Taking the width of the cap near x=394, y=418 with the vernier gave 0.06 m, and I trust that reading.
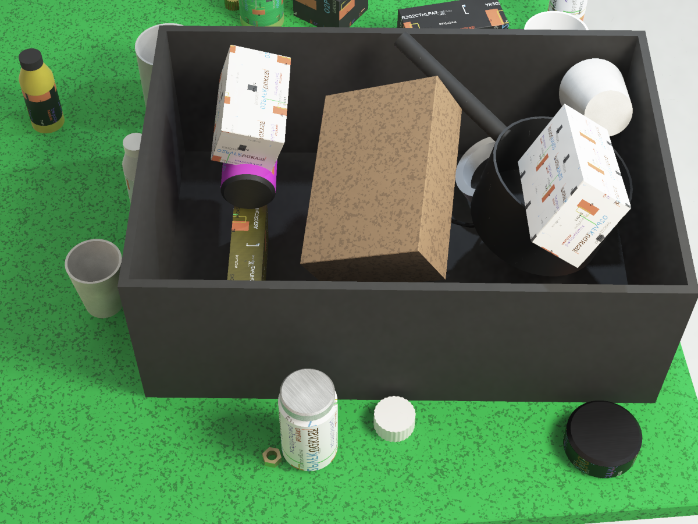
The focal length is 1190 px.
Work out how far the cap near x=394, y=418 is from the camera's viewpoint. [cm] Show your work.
Physical span = 6.0 cm (as stated)
Endpoints: (374, 417), (414, 420)
Apparent span = sqrt((414 - 374)**2 + (420 - 417)**2) = 40 px
Depth = focal length * physical span / apparent span = 1190 * 6.0 / 40 = 178.5 cm
